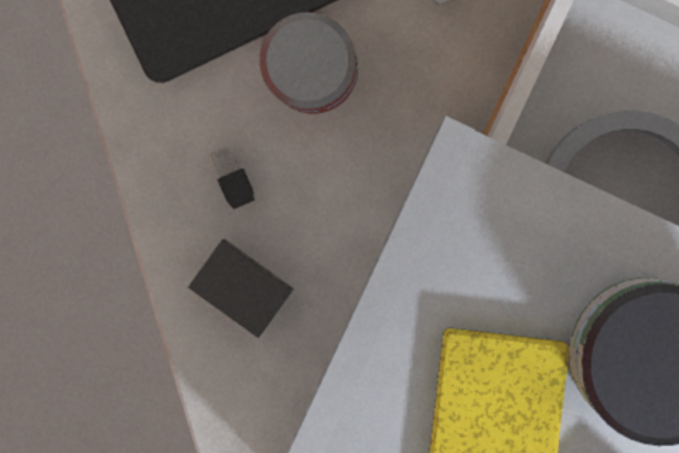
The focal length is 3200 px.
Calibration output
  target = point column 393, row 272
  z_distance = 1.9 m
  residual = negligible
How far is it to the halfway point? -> 0.95 m
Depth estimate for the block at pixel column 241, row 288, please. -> Approx. 2.27 m
